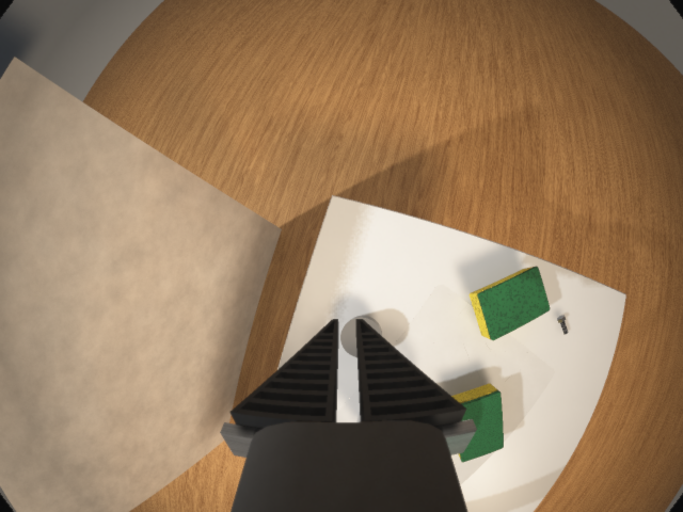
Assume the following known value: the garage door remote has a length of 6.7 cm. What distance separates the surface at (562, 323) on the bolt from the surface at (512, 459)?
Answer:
22 cm.
